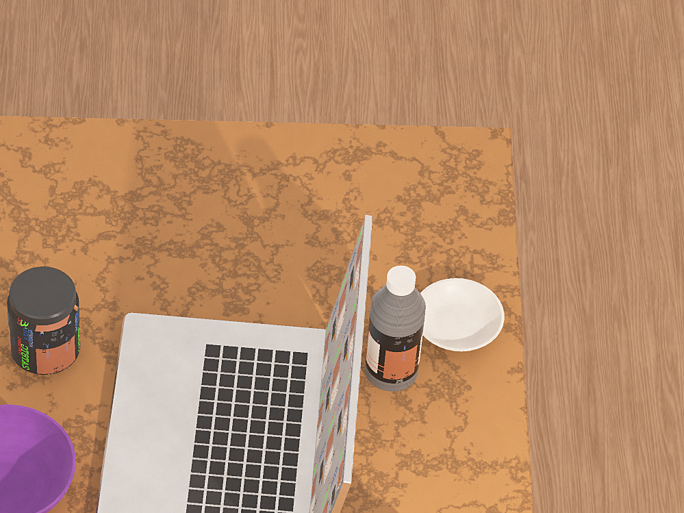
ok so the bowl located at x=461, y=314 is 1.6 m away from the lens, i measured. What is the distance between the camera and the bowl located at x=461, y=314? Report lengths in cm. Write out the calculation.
Distance from the camera = 160.0 cm (your figure)
Answer: 160.0 cm
